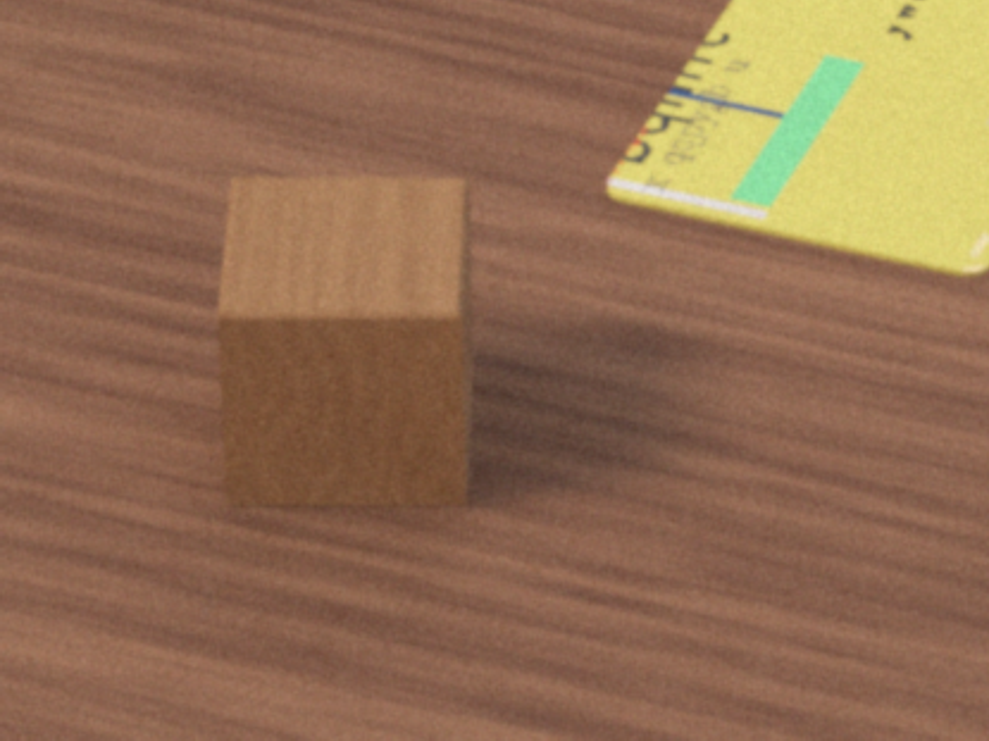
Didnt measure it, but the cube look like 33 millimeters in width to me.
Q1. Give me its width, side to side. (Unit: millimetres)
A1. Around 31 millimetres, I'd say.

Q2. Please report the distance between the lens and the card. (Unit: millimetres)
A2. About 1071 millimetres from the camera.

